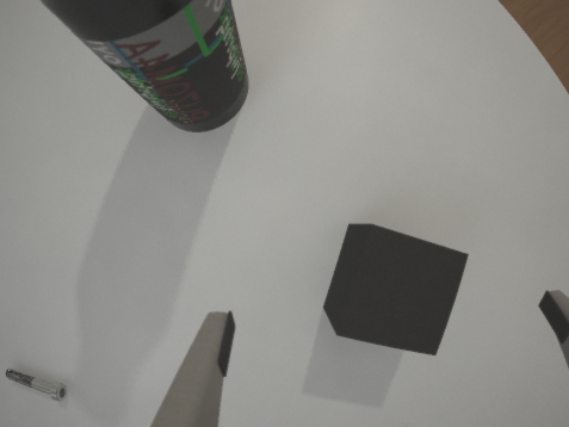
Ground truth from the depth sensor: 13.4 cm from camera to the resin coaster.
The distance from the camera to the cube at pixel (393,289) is 11.9 cm.
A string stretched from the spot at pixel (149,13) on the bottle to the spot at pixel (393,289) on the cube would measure 11.9 cm.
